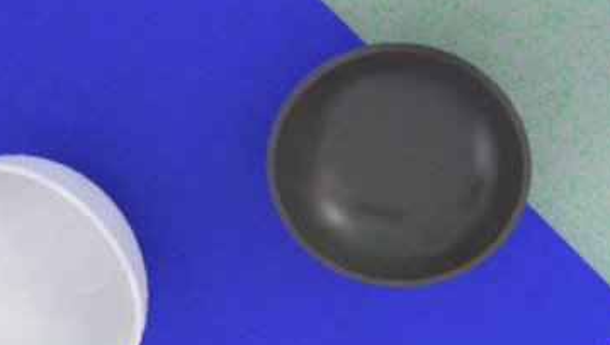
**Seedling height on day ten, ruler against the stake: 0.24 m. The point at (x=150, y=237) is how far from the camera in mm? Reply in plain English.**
Relative to the camera, the point at (x=150, y=237) sits at a depth of 314 millimeters.

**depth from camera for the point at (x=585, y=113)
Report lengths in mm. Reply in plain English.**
Measured from the camera, the point at (x=585, y=113) is 261 millimeters away.

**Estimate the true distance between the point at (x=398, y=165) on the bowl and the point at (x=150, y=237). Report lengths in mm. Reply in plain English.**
Straight-line distance, the point at (x=398, y=165) on the bowl to the point at (x=150, y=237): 118 millimeters.

